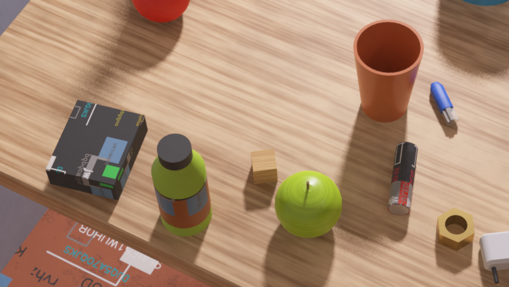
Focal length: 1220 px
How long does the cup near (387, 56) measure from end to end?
10.1 centimeters
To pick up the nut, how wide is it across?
3.4 centimeters
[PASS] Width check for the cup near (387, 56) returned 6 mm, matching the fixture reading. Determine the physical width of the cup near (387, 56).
Roughly 6 centimeters. The 6 mm figure must have the wrong number or unit.
